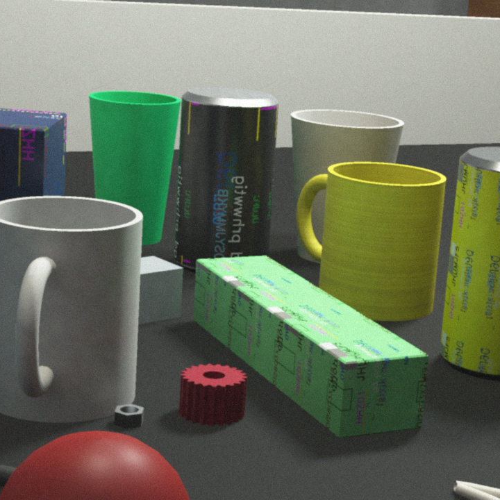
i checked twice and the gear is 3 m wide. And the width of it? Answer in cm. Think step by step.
3 m can't be right, so I'll go by the picture.
Distance: about 62.0 cm
Opposite edges: (180, 393), (245, 397)
Size in pixels = sqrt((245 - 180)^2 + (397 - 393)^2) = 65 px
Focal length: about 1280 px
Actual size = distance * size in pixels / focal length = 62.0 * 65 / 1280 = 3.1 cm
